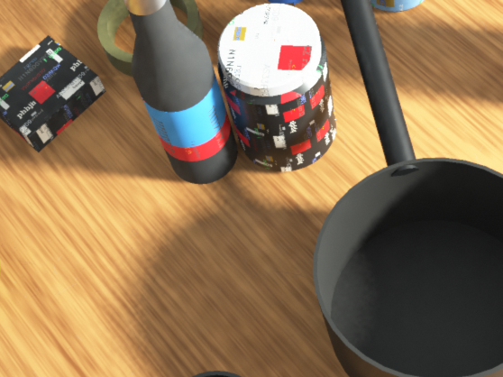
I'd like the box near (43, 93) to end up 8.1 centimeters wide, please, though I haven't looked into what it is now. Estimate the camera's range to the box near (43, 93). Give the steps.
Physical size ≈ 8.6 cm
Edges: (8, 124), (78, 60)
Size in the image = √((78 − 8)² + (124 − 60)²) = 95 px
Focal length ≈ 1020 px
Distance from the camera = focal length × physical size ÷ size in the image = 1020 × 8.6 ÷ 95 = 92.3 cm
